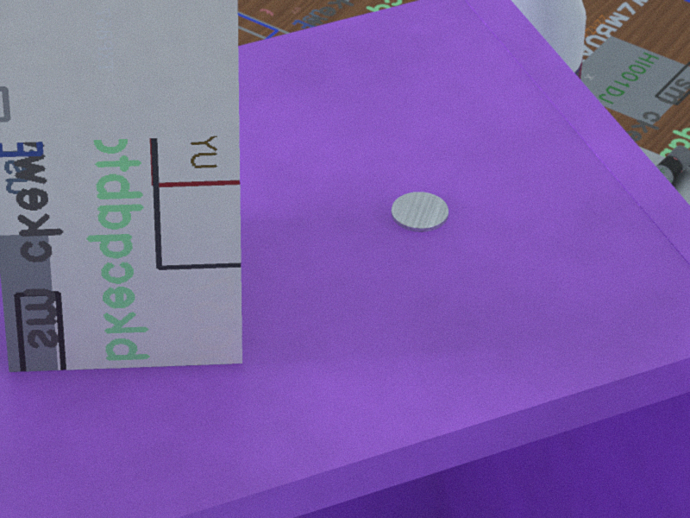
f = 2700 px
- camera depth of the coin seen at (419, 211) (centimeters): 89.7
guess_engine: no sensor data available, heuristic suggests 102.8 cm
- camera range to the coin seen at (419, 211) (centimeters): 89.7
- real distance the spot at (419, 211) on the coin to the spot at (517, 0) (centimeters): 40.3
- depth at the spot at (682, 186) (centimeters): 143.2
